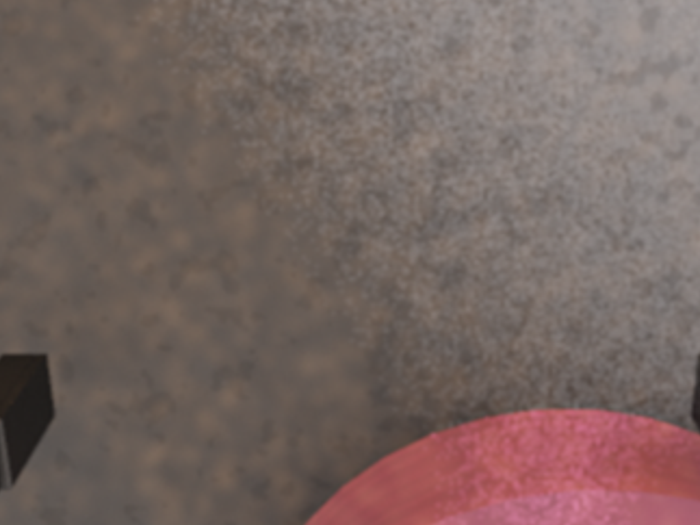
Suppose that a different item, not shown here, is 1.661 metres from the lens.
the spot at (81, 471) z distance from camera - 0.174 metres
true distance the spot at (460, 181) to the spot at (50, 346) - 0.074 metres
